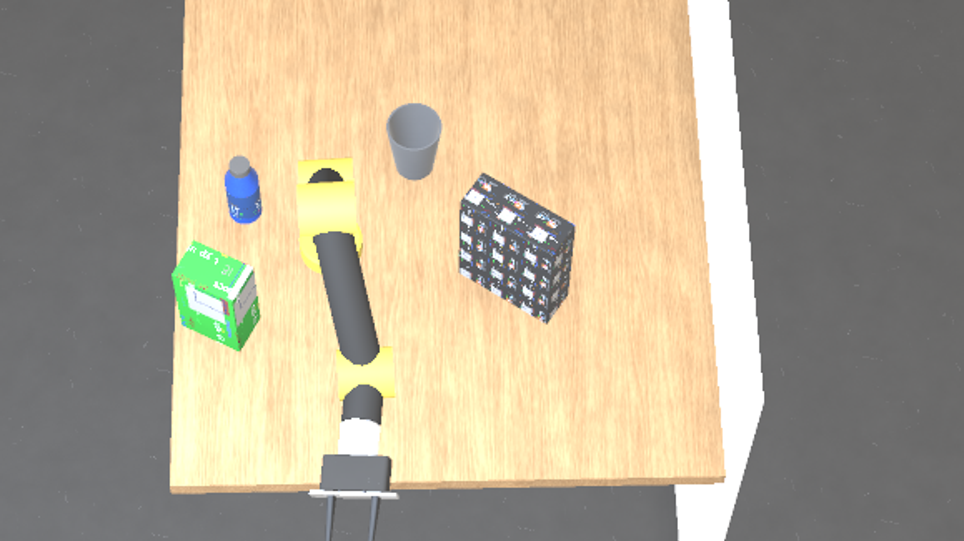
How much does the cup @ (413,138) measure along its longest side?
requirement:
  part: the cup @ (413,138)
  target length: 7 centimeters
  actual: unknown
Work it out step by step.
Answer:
Distance ≈ 354.2 cm
Opposite edges: (413, 104), (413, 178)
Size in the image = 178 - 104 = 74 px
Focal length ≈ 2440 px
Actual size = distance × size in the image / focal length = 354.2 × 74 / 2440 = 10.7 cm
